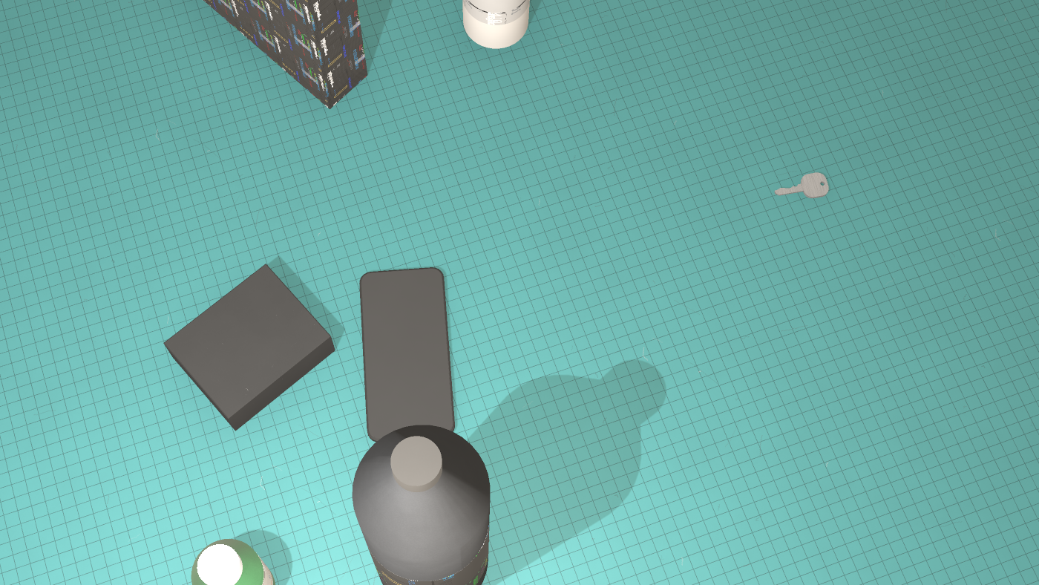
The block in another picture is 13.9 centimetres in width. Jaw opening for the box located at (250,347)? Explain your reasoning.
Distance from the camera: about 113.6 cm
Edges: (198, 387), (301, 304)
Apparent span = sqrt((301 - 198)^2 + (387 - 304)^2) = 132 px
Focal length: about 1410 px
Physical span = distance from the camera * apparent span / focal length = 113.6 * 132 / 1410 = 10.6 cm
